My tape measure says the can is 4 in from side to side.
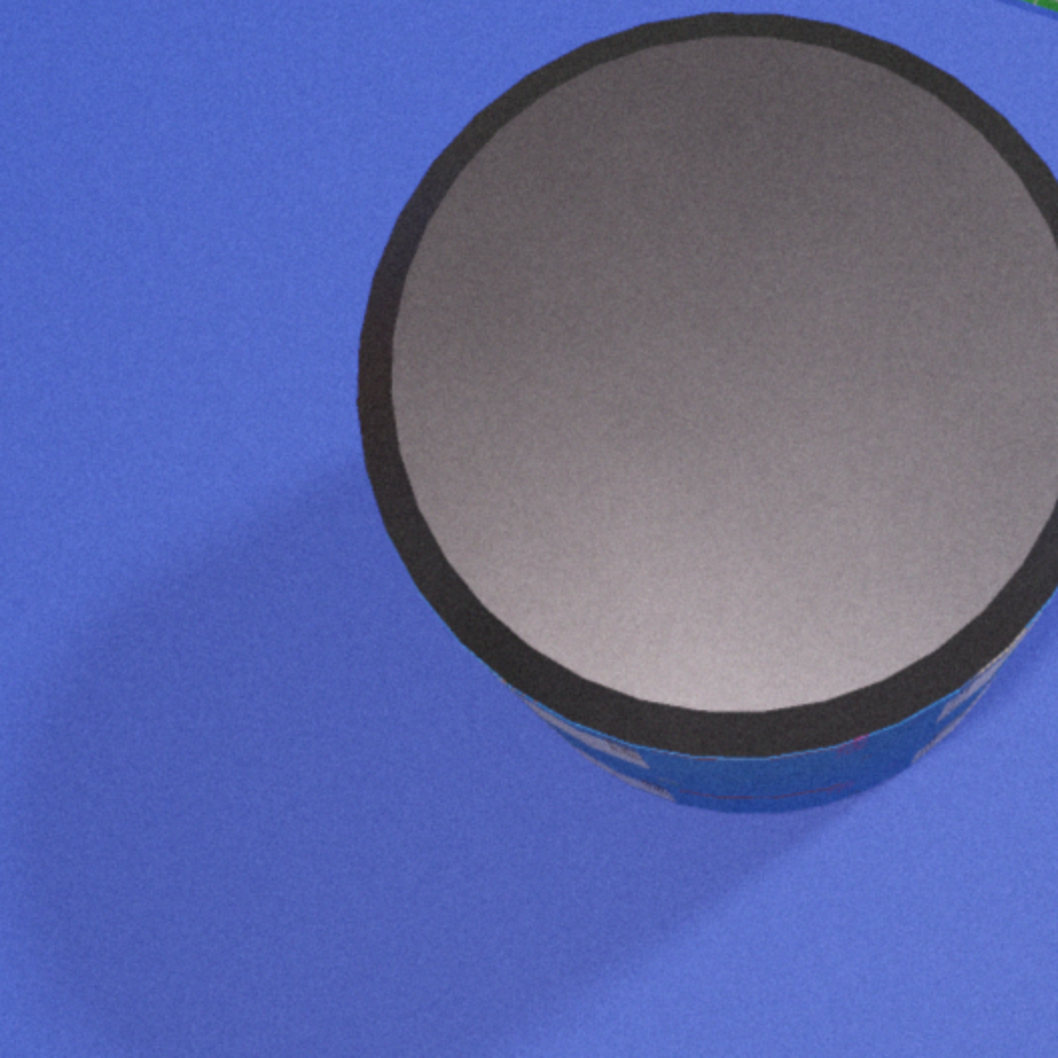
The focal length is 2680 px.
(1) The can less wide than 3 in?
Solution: No
